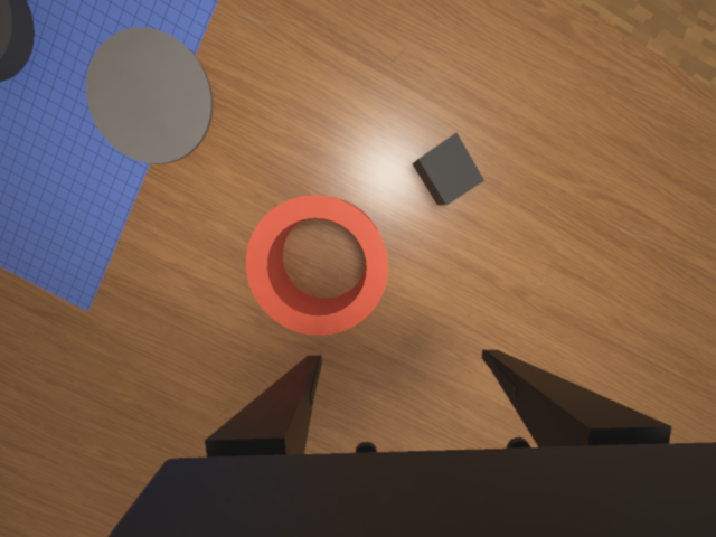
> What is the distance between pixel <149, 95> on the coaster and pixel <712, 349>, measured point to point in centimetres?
54.8 cm
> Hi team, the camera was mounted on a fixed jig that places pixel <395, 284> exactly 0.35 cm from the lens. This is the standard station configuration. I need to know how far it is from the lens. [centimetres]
0.35 cm can't be right. It looks like about 29.6 cm.
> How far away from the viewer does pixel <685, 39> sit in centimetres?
88.8 cm
